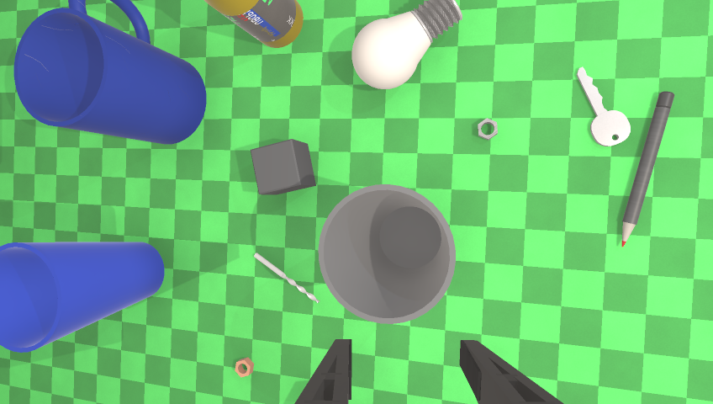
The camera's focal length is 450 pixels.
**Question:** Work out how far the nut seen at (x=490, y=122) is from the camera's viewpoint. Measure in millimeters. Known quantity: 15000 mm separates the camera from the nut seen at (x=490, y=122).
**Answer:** It looks closer to 311 mm, so I'd double-check that 15000 mm.

